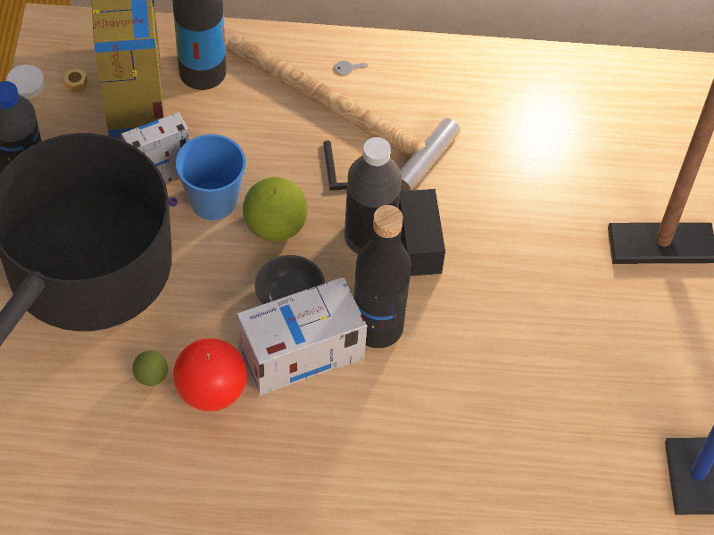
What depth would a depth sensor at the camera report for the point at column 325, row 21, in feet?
8.2

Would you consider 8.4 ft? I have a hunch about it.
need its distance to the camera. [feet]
8.2

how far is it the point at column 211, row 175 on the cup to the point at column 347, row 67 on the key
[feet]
0.8

